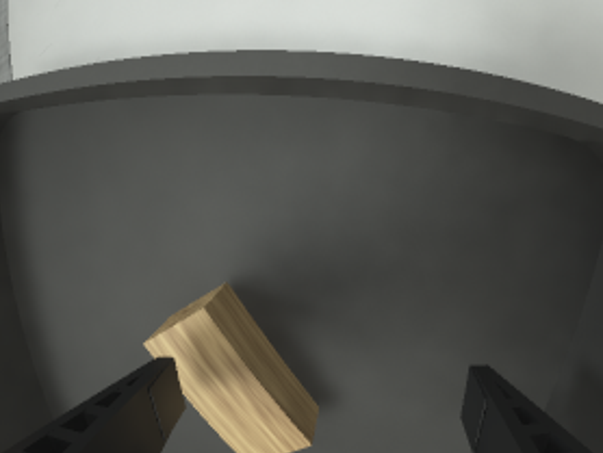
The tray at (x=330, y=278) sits 0.11 metres from the camera.
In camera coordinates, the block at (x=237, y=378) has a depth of 0.1 metres.
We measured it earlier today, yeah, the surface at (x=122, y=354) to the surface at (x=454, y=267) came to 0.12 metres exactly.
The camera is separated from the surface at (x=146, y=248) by 0.12 metres.
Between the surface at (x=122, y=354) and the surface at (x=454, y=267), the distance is 0.12 metres.
